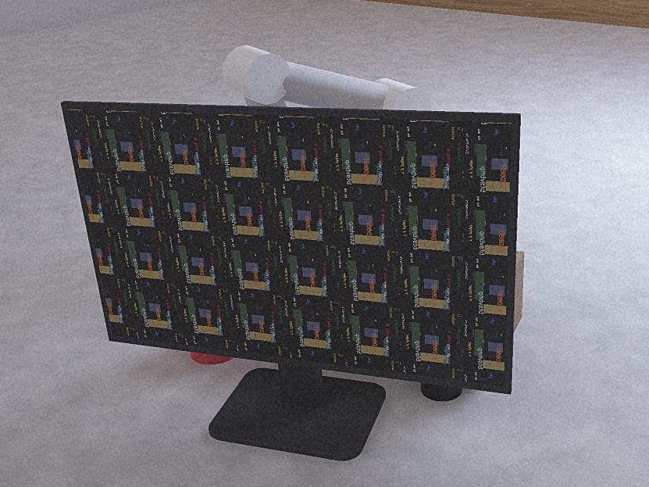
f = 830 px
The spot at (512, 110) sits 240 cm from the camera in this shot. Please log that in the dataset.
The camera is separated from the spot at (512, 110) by 240 cm.
